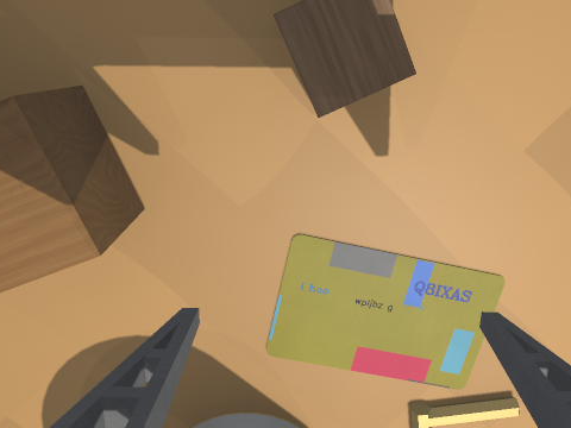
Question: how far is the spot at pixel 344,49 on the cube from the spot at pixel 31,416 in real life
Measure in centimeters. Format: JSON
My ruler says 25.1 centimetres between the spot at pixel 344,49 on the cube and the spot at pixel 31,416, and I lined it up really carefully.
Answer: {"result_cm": 25.1}

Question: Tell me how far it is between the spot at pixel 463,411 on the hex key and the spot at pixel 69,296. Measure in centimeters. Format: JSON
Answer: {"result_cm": 21.4}

